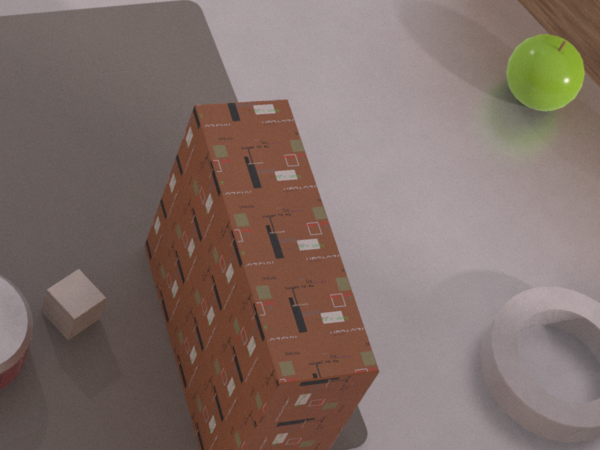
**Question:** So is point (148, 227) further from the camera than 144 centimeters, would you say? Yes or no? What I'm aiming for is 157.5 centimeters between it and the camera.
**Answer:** No

